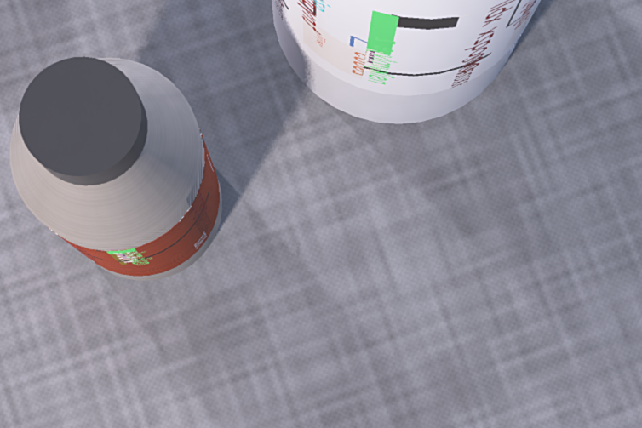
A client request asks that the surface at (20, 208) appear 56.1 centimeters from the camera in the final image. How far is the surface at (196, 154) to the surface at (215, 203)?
6.6 centimeters

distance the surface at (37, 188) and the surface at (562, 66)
20.1 centimeters

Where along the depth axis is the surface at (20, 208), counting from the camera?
44.8 centimeters

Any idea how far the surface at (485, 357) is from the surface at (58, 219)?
16.3 centimeters

